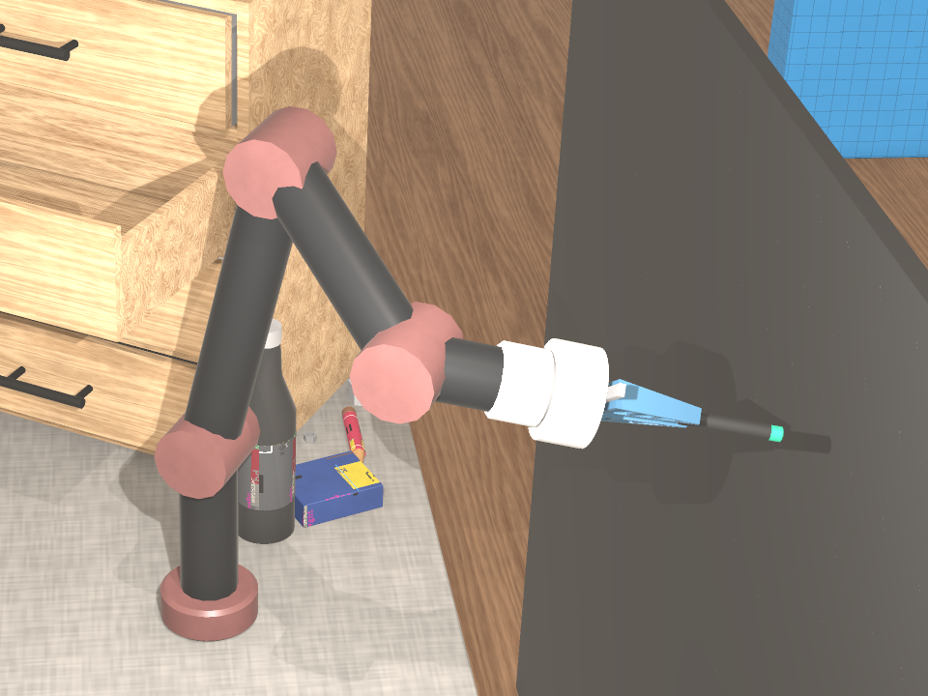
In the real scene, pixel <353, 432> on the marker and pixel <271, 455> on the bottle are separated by 22 cm, point to point.
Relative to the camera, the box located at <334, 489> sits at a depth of 208 cm.
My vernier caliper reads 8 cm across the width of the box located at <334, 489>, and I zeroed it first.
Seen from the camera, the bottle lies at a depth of 181 cm.
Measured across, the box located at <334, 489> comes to 8 cm.
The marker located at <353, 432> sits 200 cm from the camera.
